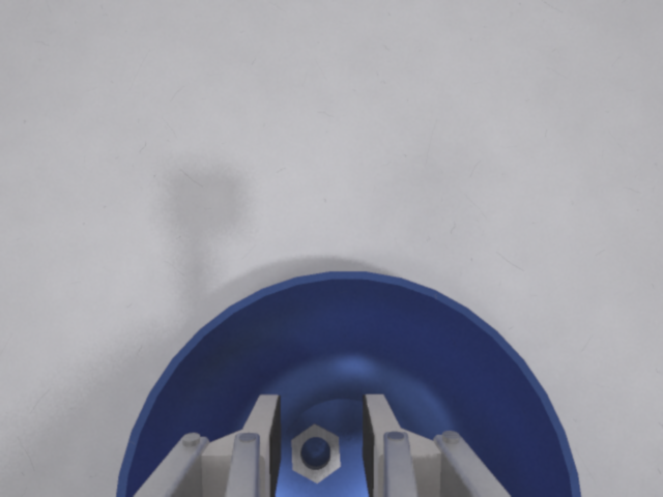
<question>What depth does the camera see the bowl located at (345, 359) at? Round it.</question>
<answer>Roughly 21 centimetres</answer>
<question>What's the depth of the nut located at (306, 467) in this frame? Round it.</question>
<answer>Roughly 19 centimetres</answer>
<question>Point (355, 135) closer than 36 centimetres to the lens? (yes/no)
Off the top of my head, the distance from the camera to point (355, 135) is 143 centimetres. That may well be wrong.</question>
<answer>Yes</answer>
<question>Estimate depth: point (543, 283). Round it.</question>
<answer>Roughly 23 centimetres</answer>
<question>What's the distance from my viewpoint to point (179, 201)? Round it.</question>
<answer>Roughly 24 centimetres</answer>
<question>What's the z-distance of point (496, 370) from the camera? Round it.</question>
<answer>Roughly 17 centimetres</answer>
